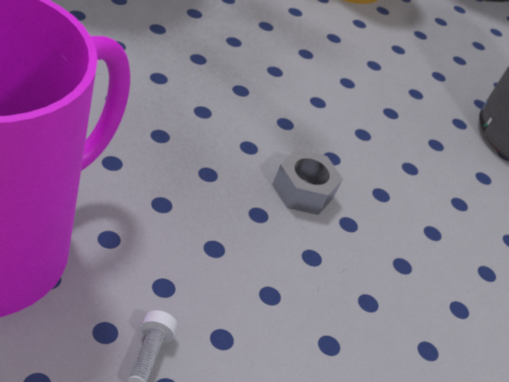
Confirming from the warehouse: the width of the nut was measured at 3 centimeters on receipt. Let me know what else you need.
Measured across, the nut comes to 3 centimeters.
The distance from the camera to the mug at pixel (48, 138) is 21.7 centimeters.
